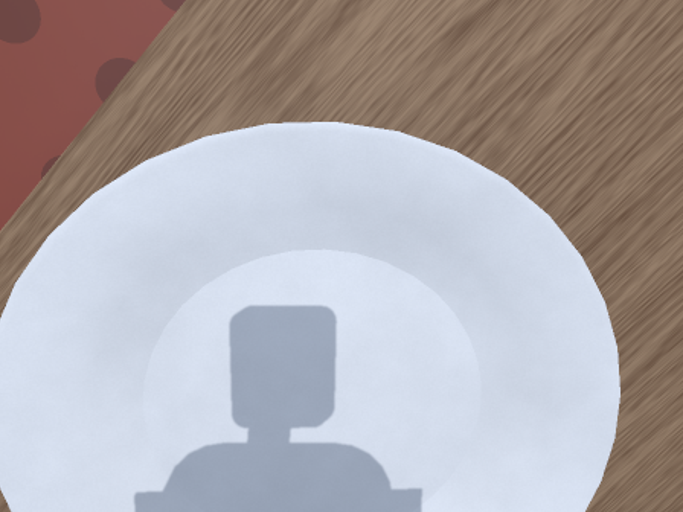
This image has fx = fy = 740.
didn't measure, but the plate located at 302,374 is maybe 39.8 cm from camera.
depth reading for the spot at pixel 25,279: 24.7 cm.
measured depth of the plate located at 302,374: 28.8 cm.
